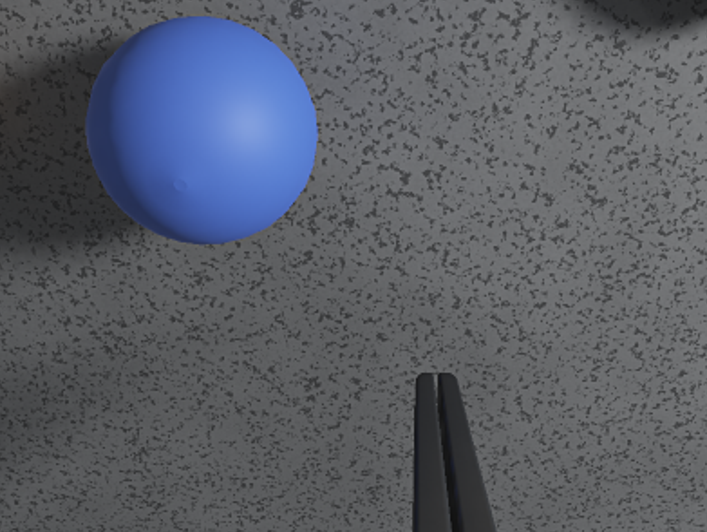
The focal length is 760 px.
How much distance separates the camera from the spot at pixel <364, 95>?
Roughly 16.6 cm
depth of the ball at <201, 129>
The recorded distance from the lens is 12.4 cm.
12.4 cm
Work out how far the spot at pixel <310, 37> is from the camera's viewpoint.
Roughly 15.4 cm
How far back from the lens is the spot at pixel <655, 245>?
Roughly 17.8 cm
